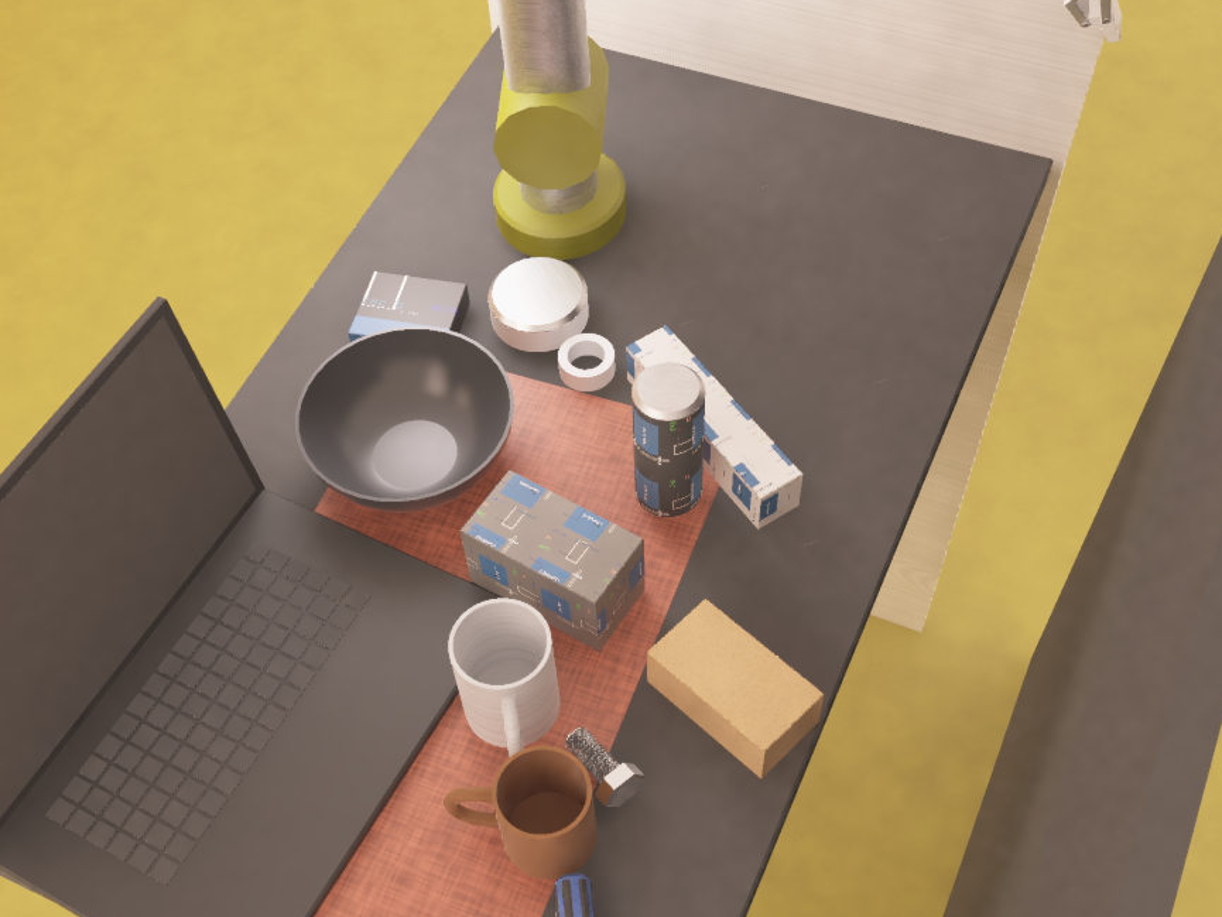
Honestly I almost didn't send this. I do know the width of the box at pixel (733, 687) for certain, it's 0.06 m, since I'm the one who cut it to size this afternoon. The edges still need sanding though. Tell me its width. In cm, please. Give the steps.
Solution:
True span ≈ 6.0 cm (as stated)
So the width is 6.0 cm.
